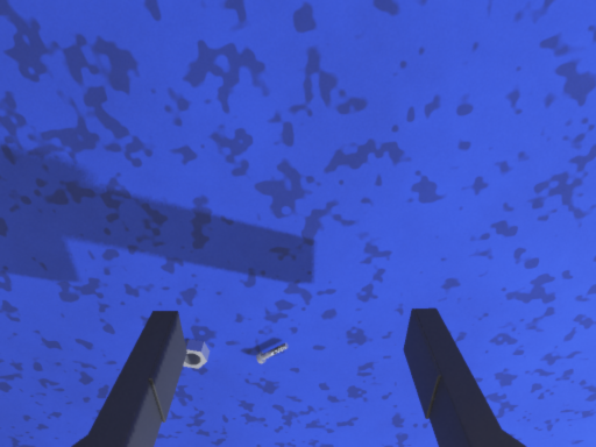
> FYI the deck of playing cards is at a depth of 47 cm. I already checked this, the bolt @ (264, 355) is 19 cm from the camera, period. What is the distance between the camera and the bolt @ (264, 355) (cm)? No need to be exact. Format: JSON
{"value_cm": 19}
